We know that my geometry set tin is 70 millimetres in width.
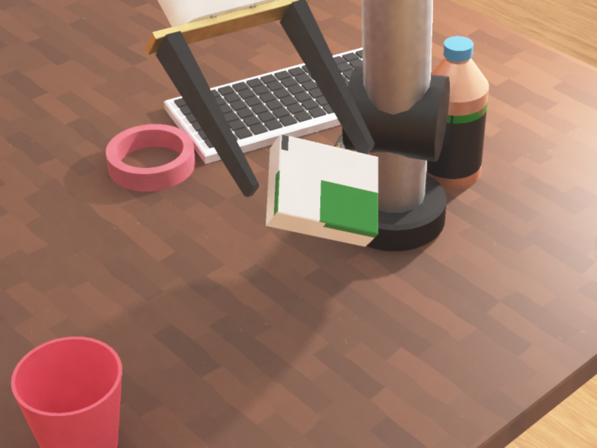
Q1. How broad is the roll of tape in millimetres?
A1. 95

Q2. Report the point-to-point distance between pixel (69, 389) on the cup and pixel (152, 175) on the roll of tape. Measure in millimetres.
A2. 335

